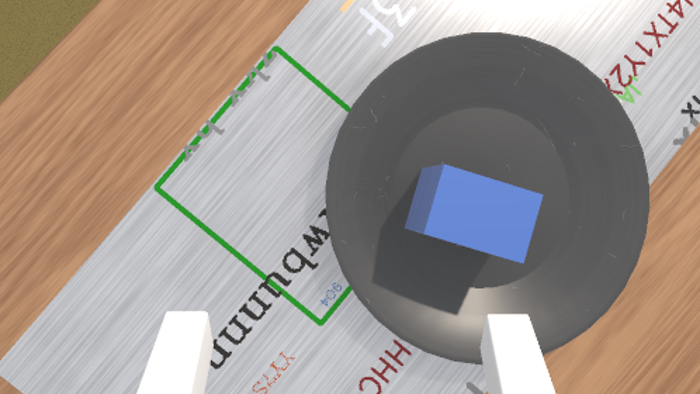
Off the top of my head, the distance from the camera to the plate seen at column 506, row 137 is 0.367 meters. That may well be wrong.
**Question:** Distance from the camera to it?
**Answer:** Close to 0.415 meters.

